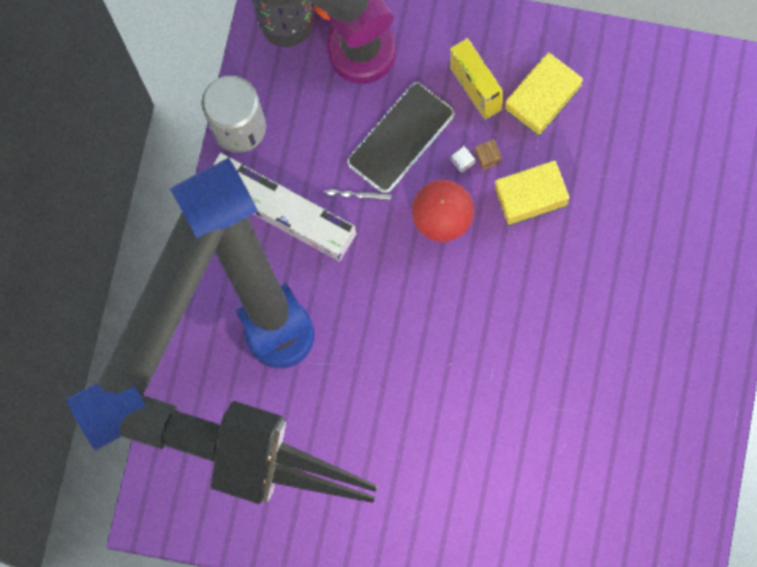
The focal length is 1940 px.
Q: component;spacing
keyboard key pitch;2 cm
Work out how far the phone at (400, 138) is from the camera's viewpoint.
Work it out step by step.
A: Physical span ~ 15.0 cm
Opposite edges: (365, 178), (435, 96)
Span in pixels = sqrt((435 - 365)**2 + (178 - 96)**2) = 108 px
Depth = focal length * physical span / span in pixels = 1940 * 15.0 / 108 = 269.4 cm
